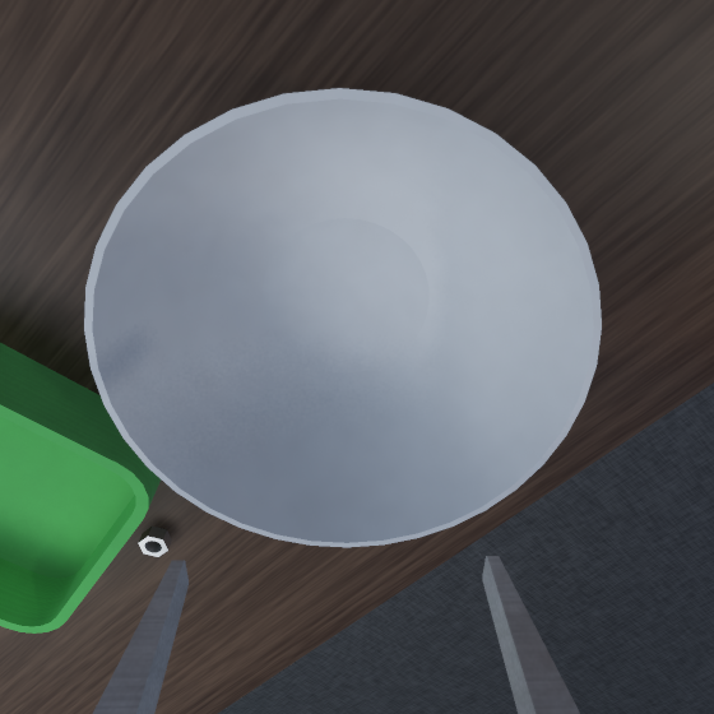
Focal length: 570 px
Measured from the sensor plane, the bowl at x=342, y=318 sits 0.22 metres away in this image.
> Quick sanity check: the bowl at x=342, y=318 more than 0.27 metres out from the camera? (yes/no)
No.
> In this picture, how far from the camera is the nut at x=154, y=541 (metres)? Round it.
0.27
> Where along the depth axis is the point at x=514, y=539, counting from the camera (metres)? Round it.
1.17
